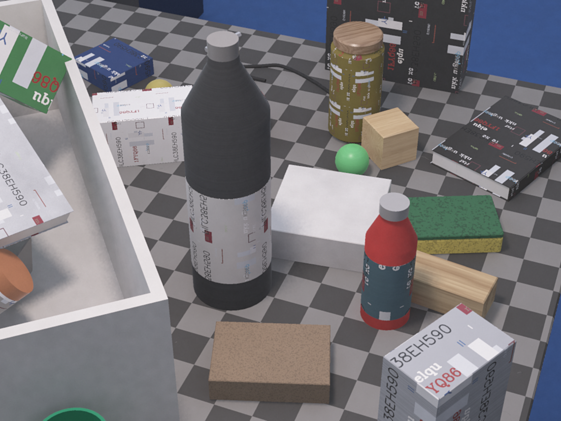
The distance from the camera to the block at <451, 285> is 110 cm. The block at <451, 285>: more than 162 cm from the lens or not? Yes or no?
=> No.
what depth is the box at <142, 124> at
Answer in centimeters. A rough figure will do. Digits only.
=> 129
